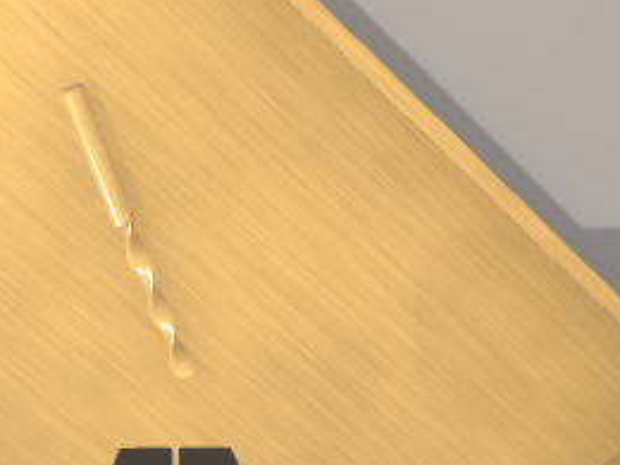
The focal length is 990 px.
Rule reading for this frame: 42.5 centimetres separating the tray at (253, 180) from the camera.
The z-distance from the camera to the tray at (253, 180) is 42.5 centimetres.
